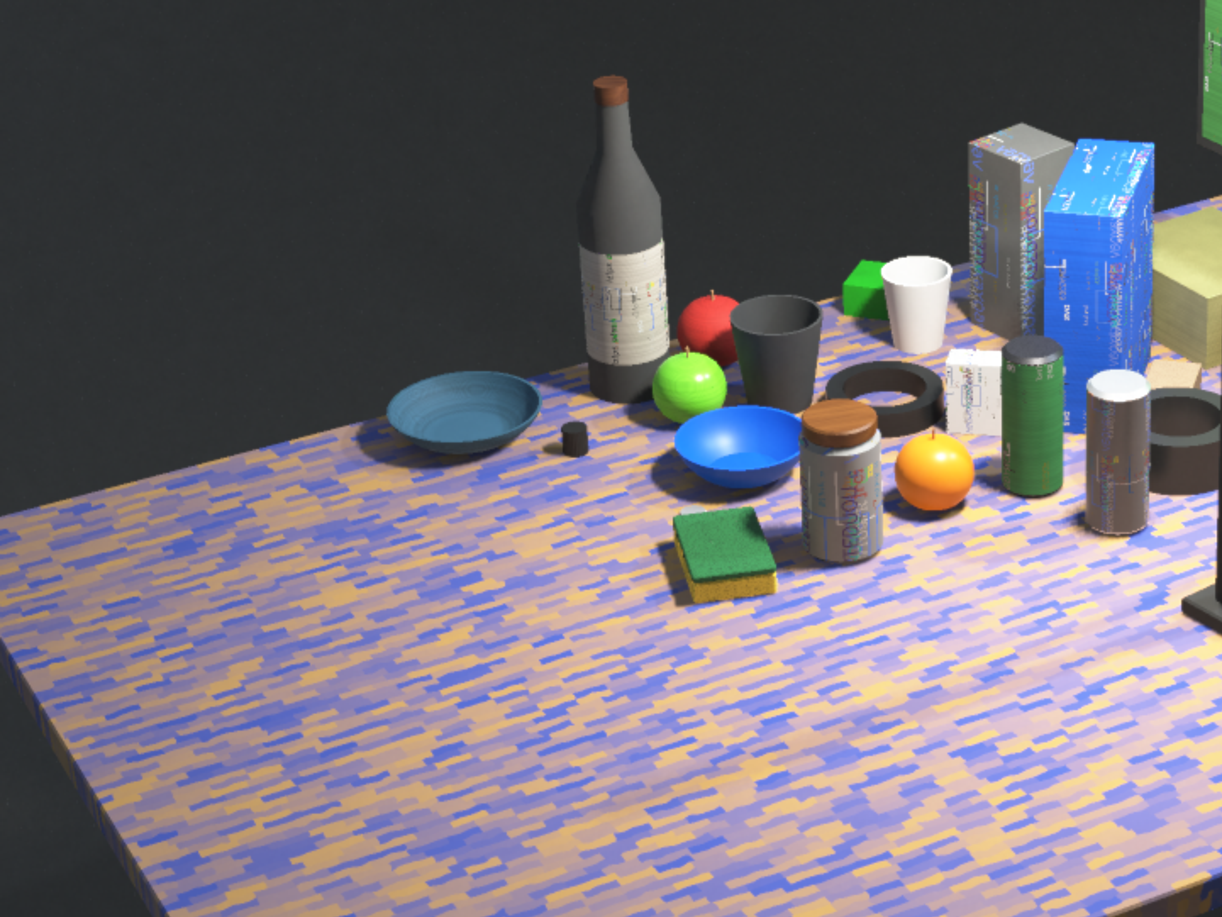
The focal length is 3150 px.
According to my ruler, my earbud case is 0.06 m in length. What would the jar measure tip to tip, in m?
0.14
